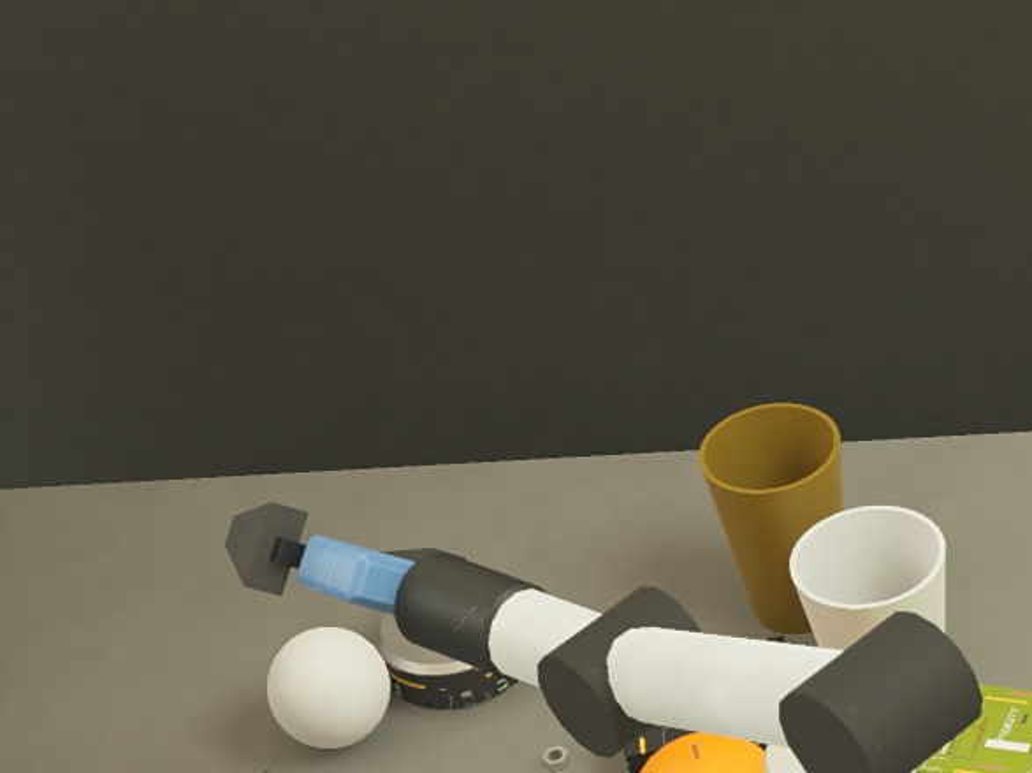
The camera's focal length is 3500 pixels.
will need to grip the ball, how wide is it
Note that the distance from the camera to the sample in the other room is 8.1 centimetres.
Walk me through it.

Depth ≈ 190.2 cm
Endpoints: (268, 687), (389, 687)
Size in the image = 389 - 268 = 121 px
Real size = depth · size in the image / focal length = 190.2 · 121 / 3500 = 6.6 cm
